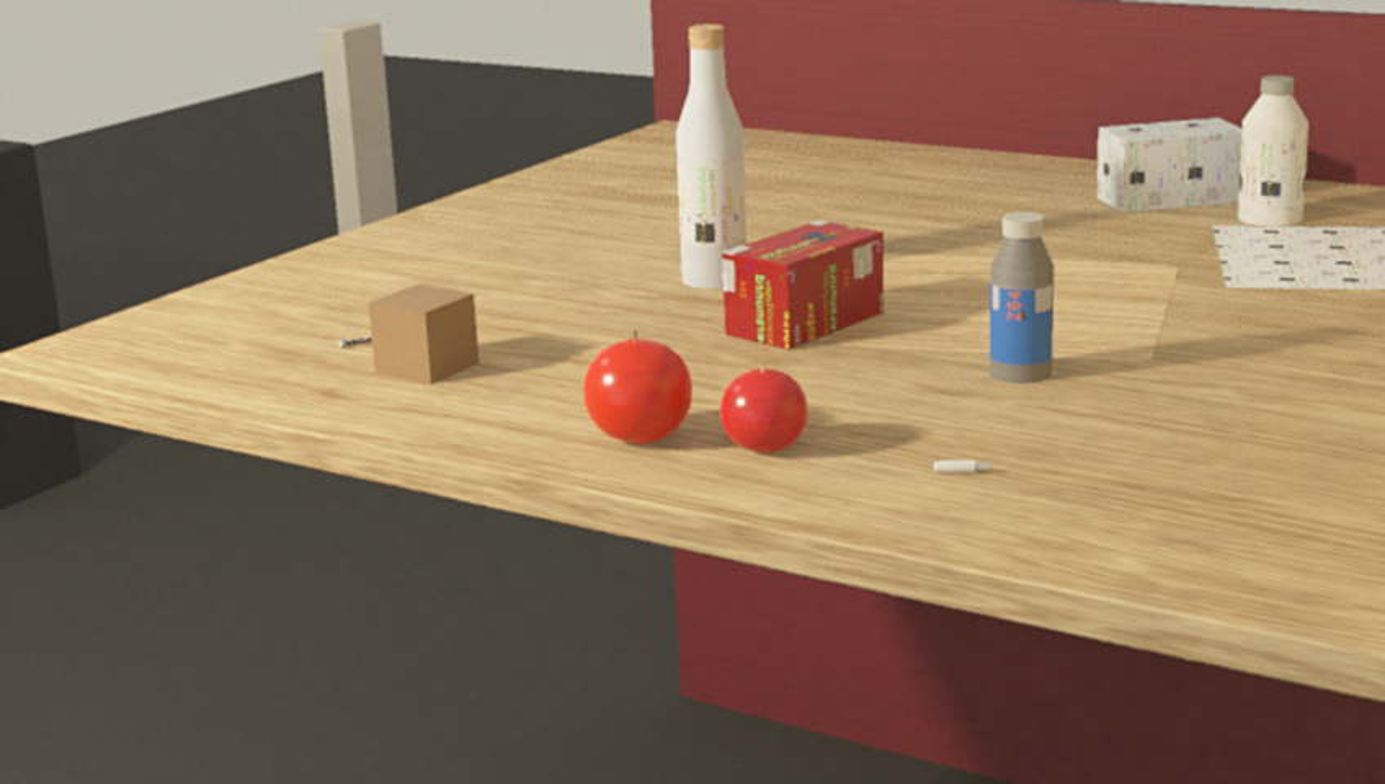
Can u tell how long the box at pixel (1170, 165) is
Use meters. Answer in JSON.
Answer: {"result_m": 0.14}
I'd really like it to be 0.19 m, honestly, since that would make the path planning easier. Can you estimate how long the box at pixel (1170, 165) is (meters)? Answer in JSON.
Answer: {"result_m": 0.14}
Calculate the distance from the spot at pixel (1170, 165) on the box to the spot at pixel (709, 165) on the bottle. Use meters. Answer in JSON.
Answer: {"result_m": 0.52}
